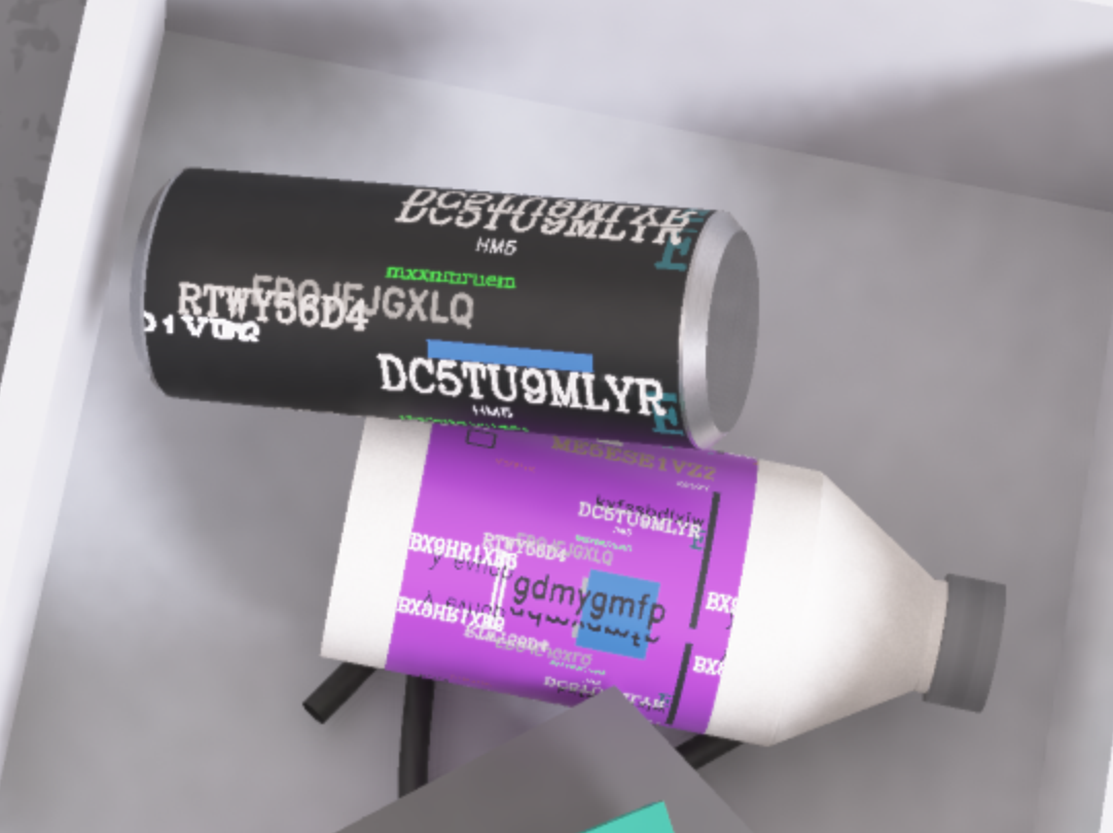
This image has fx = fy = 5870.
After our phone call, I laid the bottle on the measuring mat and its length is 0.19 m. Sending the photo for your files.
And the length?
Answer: 0.19 m
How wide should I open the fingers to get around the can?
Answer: 0.07 m
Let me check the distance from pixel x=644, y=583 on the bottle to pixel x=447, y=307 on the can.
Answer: 0.1 m
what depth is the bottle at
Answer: 1.66 m
